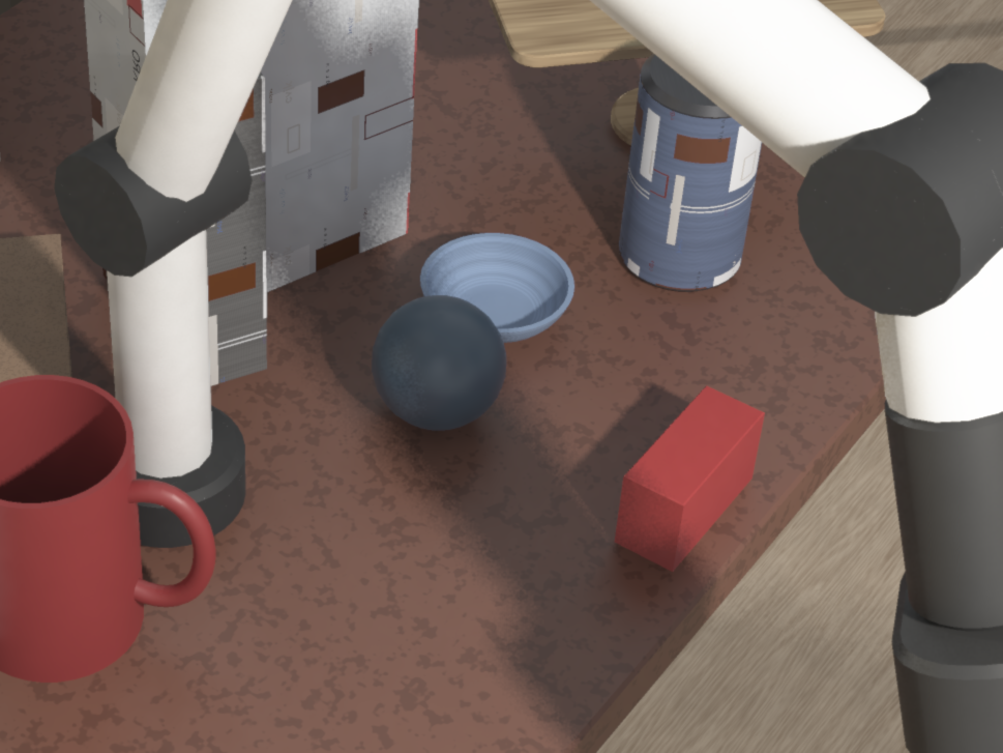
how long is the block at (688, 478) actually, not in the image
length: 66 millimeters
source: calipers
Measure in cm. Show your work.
Actual size ≈ 6.6 cm (given)
Answer: 6.6 cm
